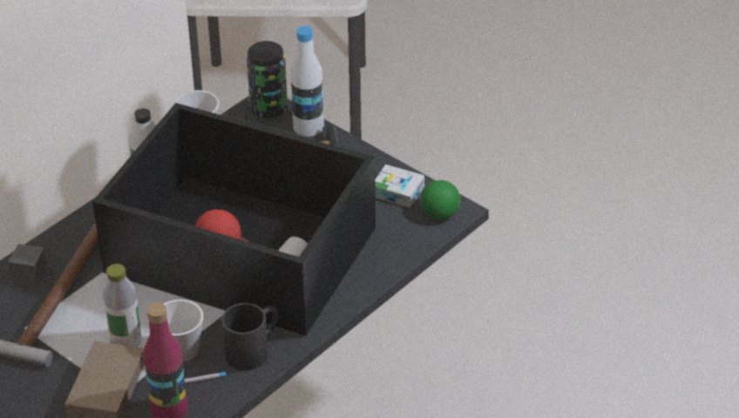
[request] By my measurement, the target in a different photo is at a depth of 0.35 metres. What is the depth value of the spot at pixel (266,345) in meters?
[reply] 2.93 metres
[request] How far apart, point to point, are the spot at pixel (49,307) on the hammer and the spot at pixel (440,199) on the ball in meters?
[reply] 0.72 metres
